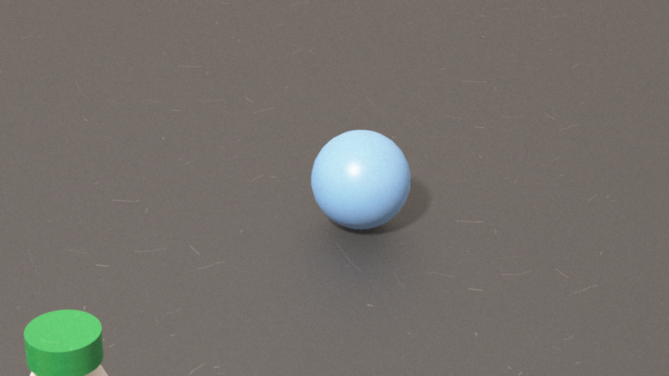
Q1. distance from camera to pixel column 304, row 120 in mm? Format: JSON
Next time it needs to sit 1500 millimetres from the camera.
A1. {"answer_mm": 1135}

